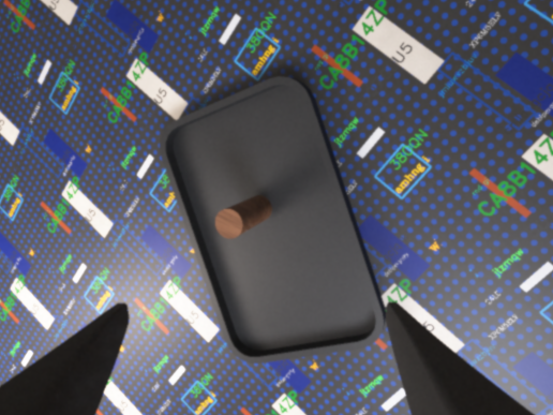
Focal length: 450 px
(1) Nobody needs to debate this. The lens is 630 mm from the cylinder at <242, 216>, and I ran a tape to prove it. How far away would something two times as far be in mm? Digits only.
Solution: 1260
